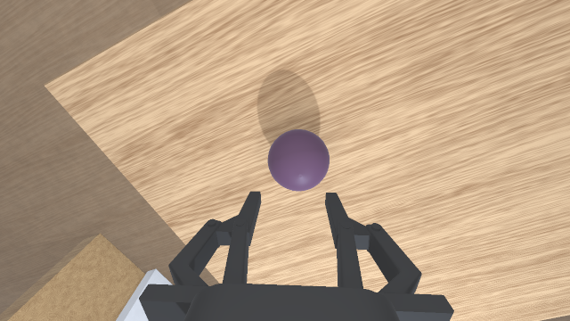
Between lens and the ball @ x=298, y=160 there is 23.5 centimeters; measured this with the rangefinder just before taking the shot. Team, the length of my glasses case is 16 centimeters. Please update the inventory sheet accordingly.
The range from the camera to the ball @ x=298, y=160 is 23.5 centimeters.
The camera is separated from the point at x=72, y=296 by 139.4 centimeters.
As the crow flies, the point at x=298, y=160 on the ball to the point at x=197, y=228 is 26.3 centimeters.
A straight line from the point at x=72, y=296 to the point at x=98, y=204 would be 60.5 centimeters long.
